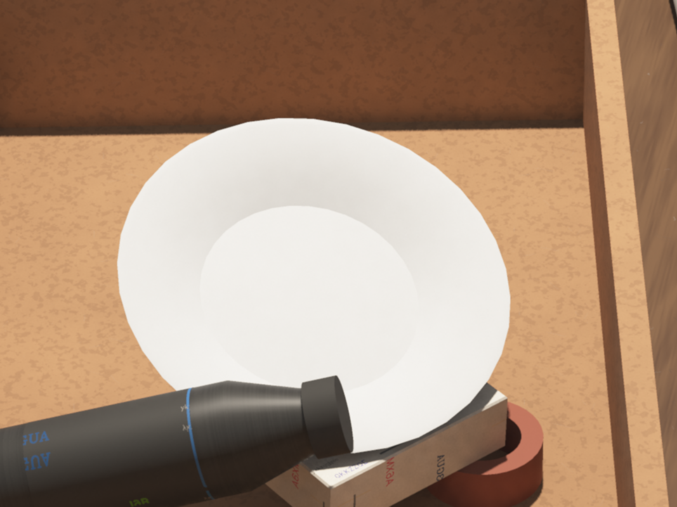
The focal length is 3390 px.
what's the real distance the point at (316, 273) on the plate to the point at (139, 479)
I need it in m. 0.14
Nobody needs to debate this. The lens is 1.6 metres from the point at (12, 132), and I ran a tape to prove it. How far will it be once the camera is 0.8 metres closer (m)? 0.8
